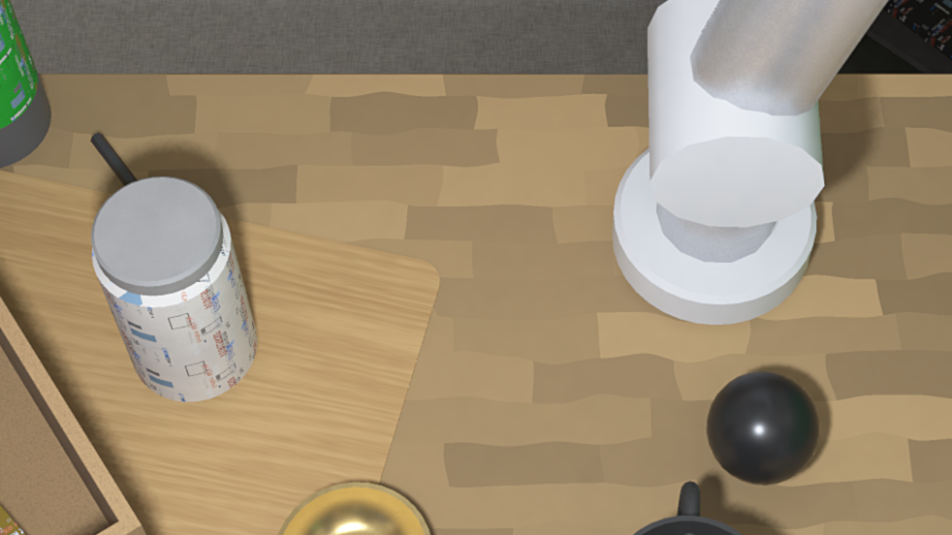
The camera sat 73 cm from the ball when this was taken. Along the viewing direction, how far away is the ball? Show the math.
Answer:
Depth ≈ 73.0 cm (from the question)
There's nothing to calculate: the depth is 73.0 cm.
